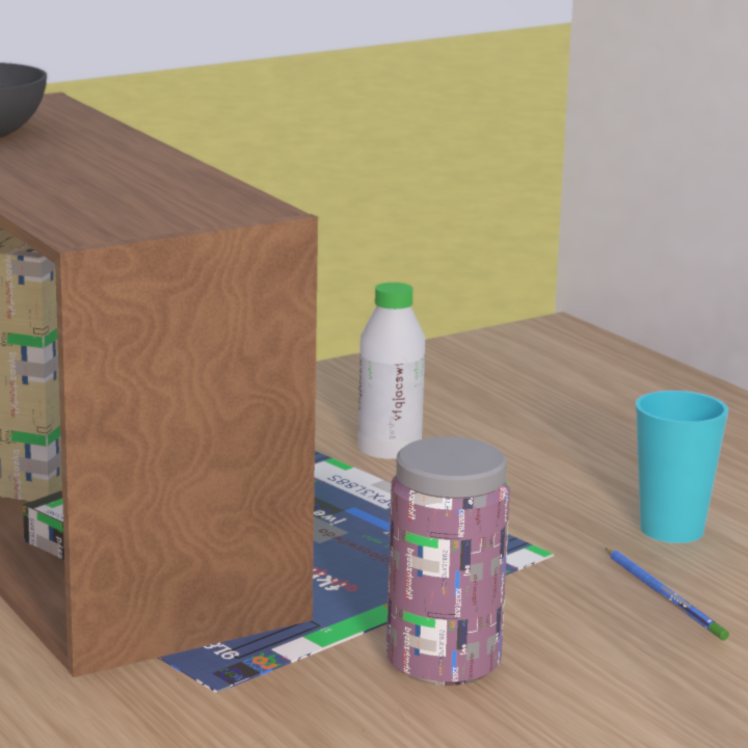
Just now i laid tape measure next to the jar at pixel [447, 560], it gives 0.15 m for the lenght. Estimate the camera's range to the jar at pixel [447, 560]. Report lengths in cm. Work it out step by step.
True size ≈ 15.0 cm (given)
Endpoints: (444, 685), (451, 437)
Apparent size = √((451 − 444)² + (685 − 437)²) = 248 px
Focal length ≈ 2030 px
Distance from the camera = focal length × true size / apparent size = 2030 × 15.0 / 248 = 122.8 cm
